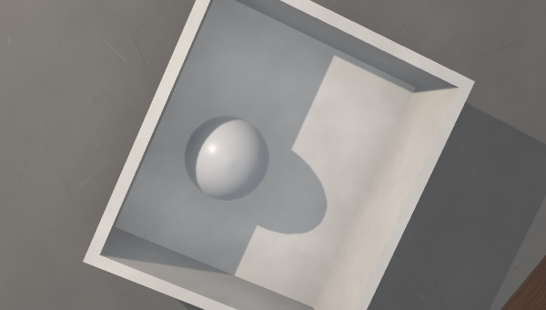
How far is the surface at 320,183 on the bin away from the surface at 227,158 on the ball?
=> 95 millimeters.
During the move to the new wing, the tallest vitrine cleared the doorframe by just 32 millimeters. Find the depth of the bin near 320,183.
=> 446 millimeters.
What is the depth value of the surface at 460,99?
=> 377 millimeters.
